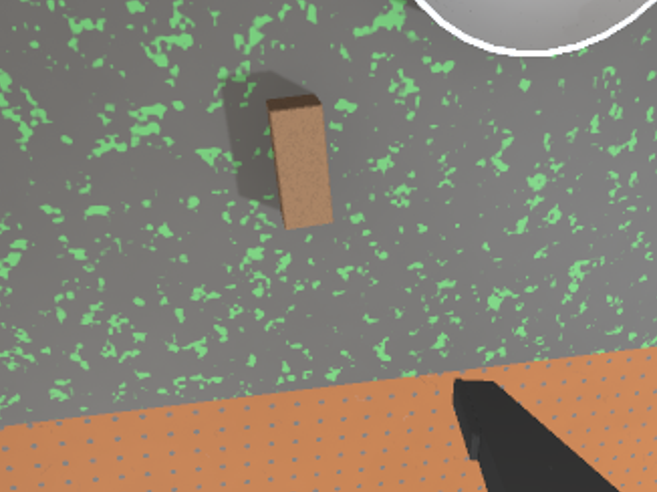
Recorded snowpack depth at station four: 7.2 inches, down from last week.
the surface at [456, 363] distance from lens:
16 inches
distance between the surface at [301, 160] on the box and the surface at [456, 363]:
8 inches
